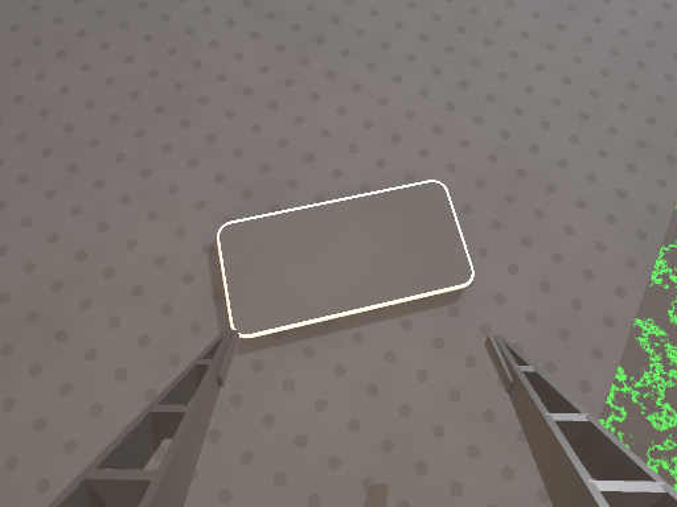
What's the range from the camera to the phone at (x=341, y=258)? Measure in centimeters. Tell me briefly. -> Roughly 20.1 cm from the viewpoint.
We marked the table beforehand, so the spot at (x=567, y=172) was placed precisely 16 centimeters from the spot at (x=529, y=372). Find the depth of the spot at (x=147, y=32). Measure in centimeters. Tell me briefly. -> The camera is 23.9 cm from the spot at (x=147, y=32).
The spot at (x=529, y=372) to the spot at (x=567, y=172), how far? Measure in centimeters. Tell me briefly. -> It's 16 cm.
